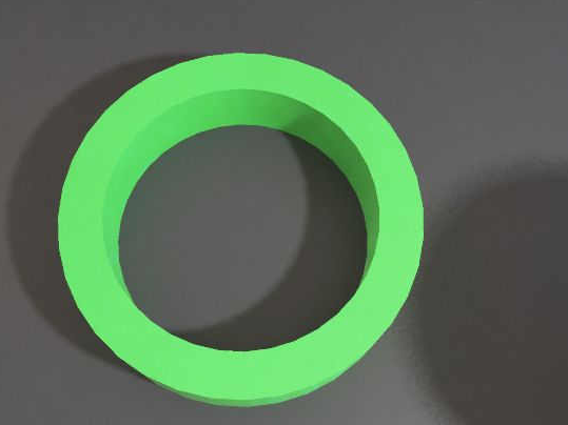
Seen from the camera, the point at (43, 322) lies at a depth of 0.213 meters.
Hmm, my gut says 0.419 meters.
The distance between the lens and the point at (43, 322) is 0.213 meters.
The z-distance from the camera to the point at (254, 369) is 0.187 meters.
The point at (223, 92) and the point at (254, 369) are 0.081 meters apart.
